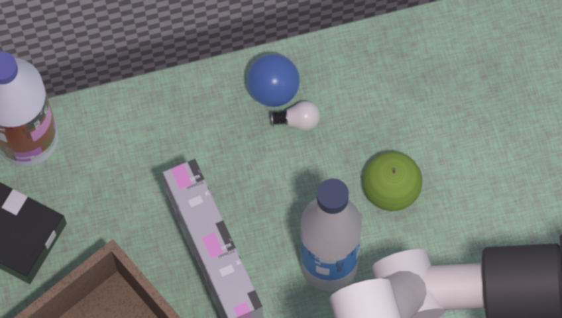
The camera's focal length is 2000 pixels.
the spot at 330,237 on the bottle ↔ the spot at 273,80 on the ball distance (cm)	24
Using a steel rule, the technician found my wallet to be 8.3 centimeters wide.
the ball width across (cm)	6
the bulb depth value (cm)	213
